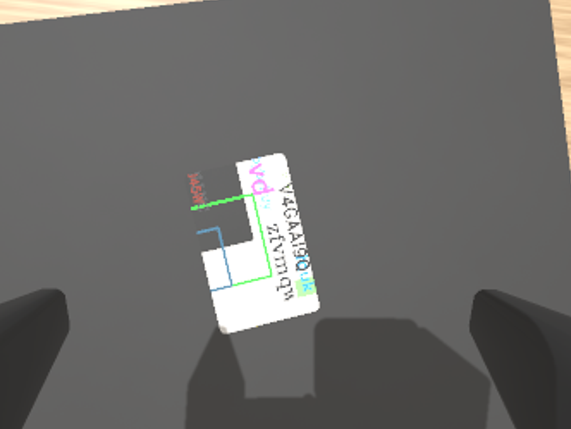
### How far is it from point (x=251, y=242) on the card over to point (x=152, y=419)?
106 millimeters.

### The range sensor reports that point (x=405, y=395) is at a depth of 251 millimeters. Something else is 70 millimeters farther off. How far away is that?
321 millimeters.

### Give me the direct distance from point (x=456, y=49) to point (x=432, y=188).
72 millimeters.

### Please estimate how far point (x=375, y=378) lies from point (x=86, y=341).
146 millimeters.

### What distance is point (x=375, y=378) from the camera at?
249 millimeters.

